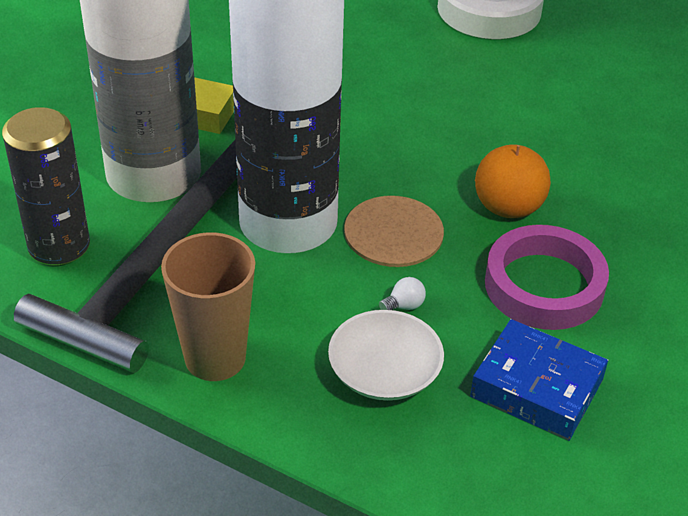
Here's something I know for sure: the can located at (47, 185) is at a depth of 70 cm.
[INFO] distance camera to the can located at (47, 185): 70 cm
